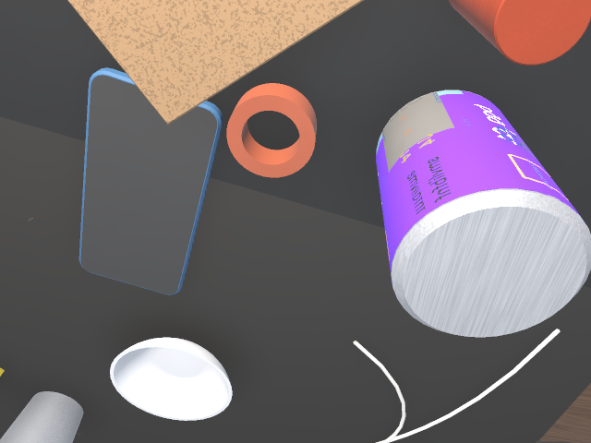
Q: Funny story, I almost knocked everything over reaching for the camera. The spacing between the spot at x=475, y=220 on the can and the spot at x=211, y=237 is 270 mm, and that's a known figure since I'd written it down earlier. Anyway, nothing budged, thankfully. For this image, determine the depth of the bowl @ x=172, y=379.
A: ~553 mm
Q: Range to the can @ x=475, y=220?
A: ~215 mm
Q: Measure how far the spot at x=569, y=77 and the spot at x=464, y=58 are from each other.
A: ~75 mm
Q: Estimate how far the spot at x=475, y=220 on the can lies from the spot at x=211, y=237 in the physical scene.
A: 270 mm
